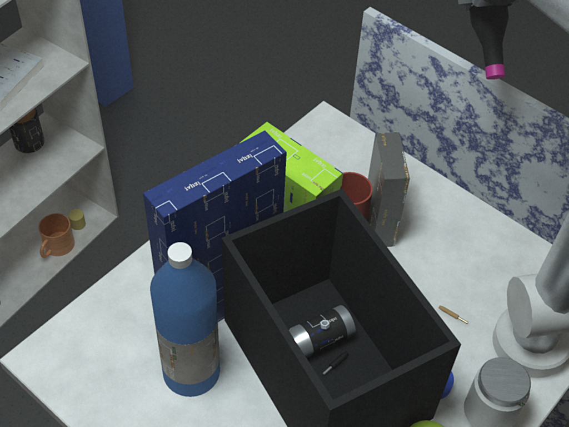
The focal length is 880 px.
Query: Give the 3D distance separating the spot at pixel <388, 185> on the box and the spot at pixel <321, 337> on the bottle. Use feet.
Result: ~0.9 feet
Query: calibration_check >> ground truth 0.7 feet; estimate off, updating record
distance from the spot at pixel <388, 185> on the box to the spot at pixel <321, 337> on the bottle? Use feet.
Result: 0.7 feet
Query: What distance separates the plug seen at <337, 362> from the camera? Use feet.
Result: ~3.7 feet
